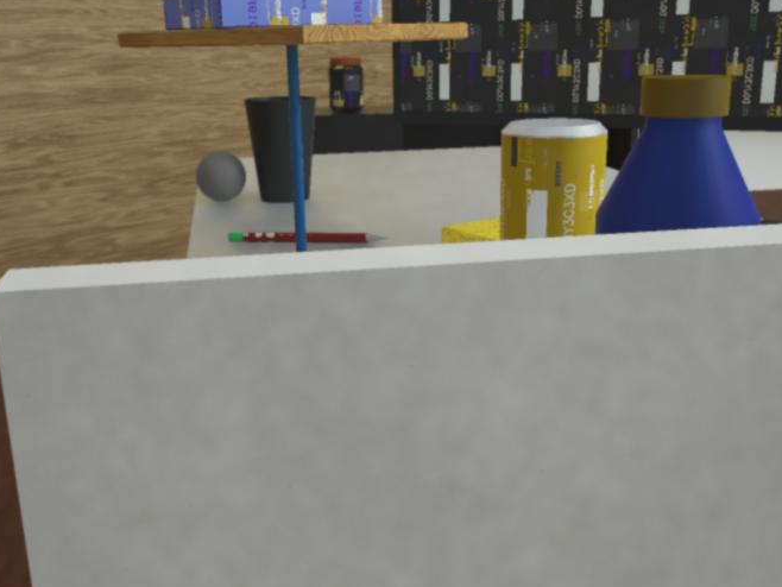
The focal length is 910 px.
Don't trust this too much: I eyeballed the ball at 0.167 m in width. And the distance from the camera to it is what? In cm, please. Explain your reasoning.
True span ≈ 5.4 cm
Edges: (196, 176), (245, 176)
Apparent span = 245 - 196 = 49 px
Depth = focal length · true span / apparent span = 910 · 5.4 / 49 = 100.3 cm
